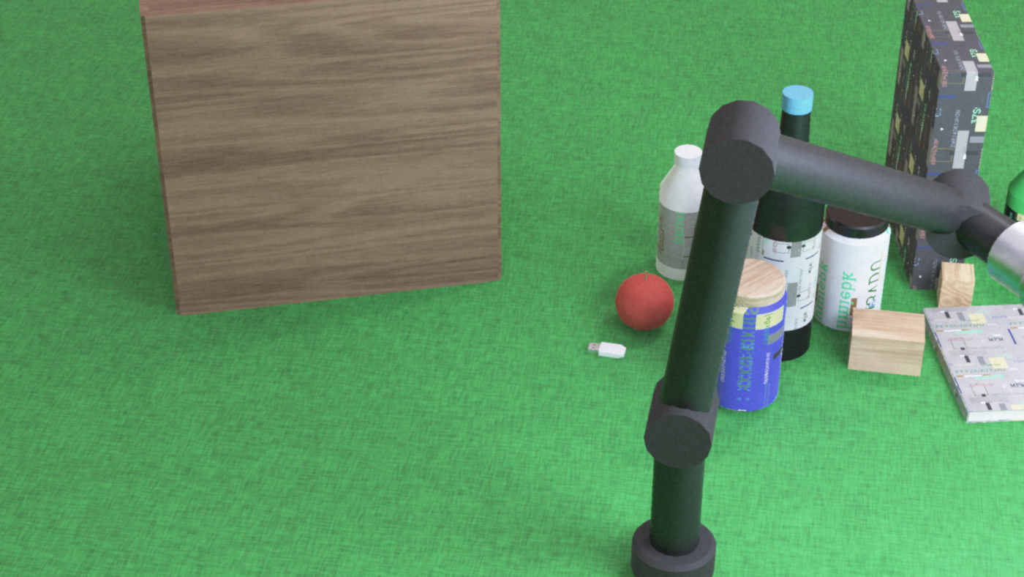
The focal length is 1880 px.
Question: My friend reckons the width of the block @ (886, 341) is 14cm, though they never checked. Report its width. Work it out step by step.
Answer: Distance ≈ 195.1 cm
Edges: (849, 338), (924, 345)
Size in pixels = √((924 − 849)² + (345 − 338)²) = 75 px
Real size = distance × size in pixels / focal length = 195.1 × 75 / 1880 = 7.8 cm
